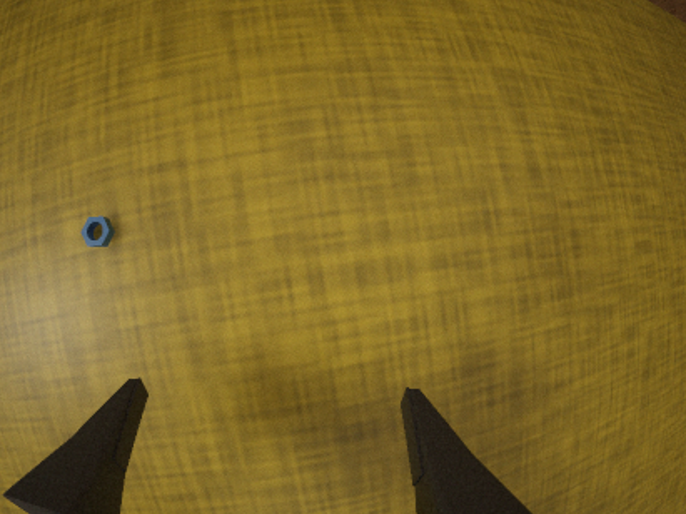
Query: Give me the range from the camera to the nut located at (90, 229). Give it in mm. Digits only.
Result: 142
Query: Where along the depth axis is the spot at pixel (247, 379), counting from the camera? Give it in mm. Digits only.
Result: 153
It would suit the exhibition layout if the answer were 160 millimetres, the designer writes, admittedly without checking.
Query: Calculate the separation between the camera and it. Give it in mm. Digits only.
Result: 153
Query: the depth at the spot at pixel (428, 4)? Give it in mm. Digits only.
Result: 184
